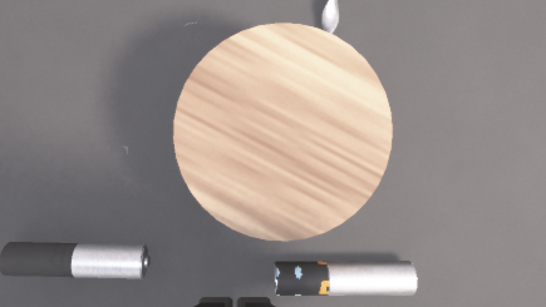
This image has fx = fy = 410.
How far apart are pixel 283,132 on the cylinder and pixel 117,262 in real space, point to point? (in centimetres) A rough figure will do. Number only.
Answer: 7
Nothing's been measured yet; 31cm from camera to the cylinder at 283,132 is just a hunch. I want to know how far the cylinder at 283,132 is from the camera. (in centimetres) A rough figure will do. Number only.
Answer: 10
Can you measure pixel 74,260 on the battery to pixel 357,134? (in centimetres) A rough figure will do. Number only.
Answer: 9
